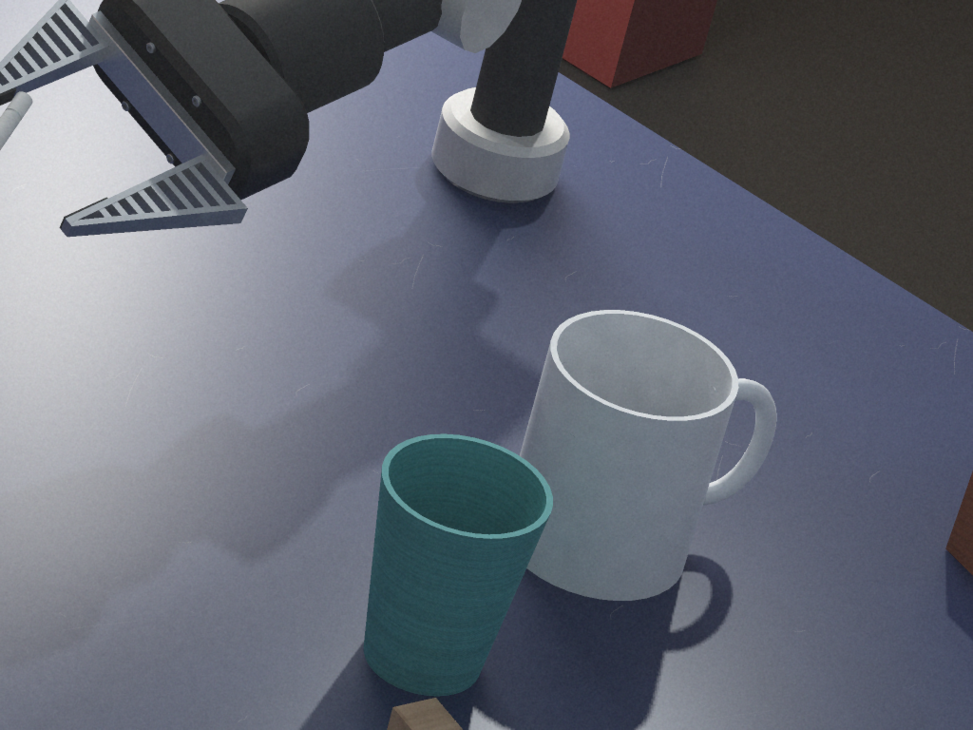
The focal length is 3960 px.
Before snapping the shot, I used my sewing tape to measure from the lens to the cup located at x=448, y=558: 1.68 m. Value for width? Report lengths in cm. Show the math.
Distance ≈ 168.0 cm (from the question)
Edge pixels: (372, 558), (523, 573)
Span in pixels = √((523 − 372)² + (573 − 558)²) = 152 px
Actual span = distance × span in pixels ÷ focal length = 168.0 × 152 ÷ 3960 = 6.4 cm
